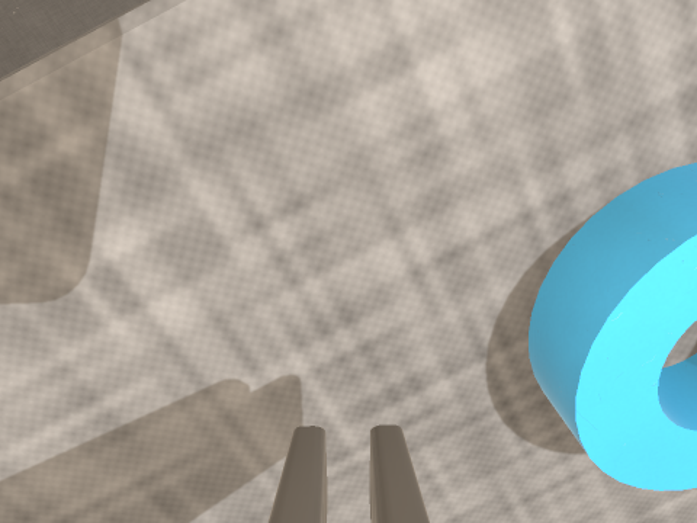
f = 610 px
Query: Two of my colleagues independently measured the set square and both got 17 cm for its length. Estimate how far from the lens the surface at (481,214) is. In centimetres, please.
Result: 10.6
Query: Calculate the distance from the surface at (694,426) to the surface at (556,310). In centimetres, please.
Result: 3.7
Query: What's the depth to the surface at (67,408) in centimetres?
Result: 10.9
